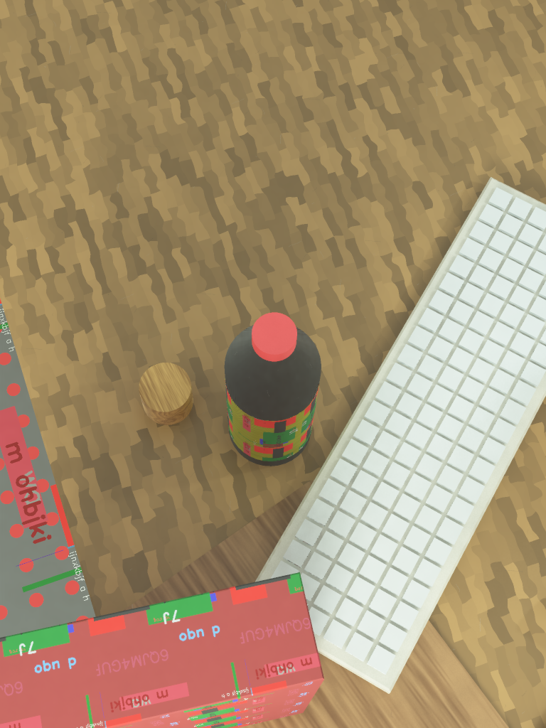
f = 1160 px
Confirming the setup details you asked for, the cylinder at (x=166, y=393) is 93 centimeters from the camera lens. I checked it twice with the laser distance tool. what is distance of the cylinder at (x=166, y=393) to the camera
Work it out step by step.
Distance ≈ 93.0 cm, as given
Answer: 93.0 cm
